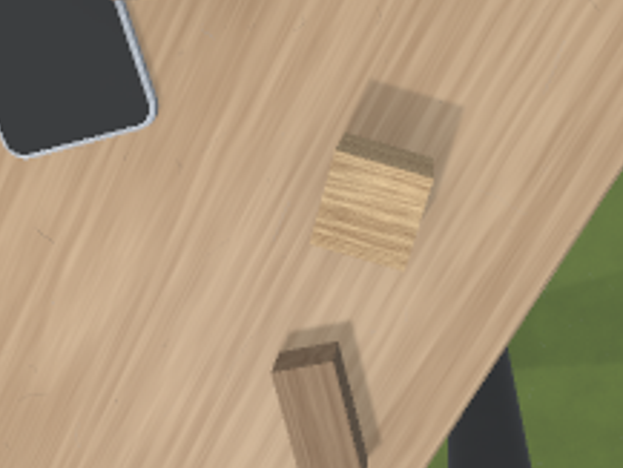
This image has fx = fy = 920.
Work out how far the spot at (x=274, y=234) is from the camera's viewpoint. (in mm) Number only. 420
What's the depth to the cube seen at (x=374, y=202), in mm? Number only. 368
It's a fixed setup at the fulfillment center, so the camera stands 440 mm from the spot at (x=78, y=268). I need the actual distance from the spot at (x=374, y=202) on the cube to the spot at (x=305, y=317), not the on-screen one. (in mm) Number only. 85
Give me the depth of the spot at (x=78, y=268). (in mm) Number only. 440
